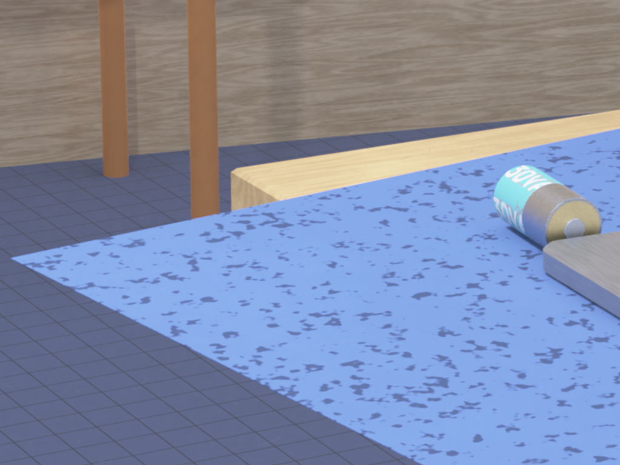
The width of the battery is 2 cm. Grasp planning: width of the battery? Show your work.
Real span ≈ 2.0 cm (from the question)
There's nothing to calculate: the width is 2.0 cm.
